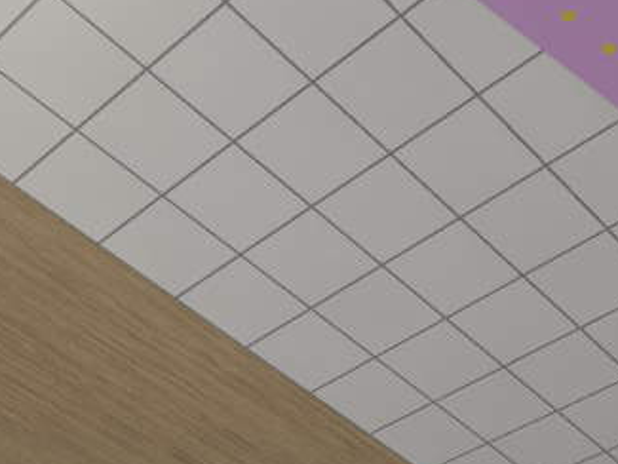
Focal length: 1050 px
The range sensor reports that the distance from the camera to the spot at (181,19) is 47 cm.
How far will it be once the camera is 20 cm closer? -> 27 cm
